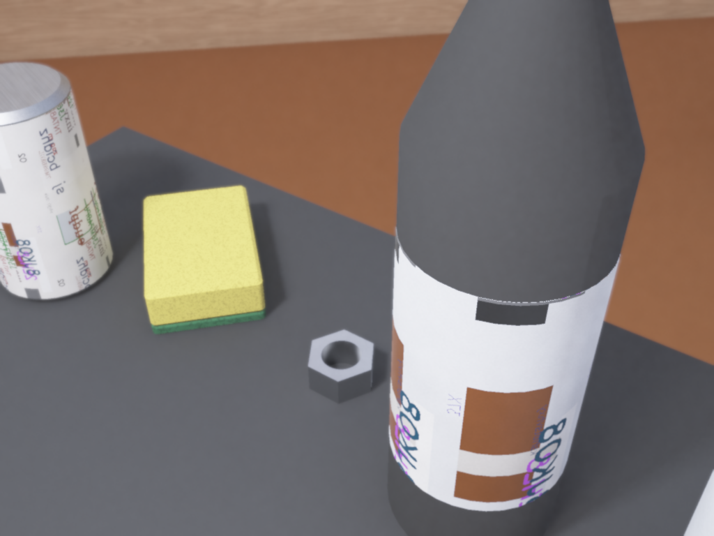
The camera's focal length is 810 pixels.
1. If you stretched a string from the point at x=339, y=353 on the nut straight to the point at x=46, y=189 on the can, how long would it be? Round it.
18 centimetres
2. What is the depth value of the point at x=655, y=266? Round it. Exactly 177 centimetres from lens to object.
177 centimetres
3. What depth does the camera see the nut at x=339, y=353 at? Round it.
41 centimetres
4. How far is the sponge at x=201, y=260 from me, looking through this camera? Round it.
44 centimetres
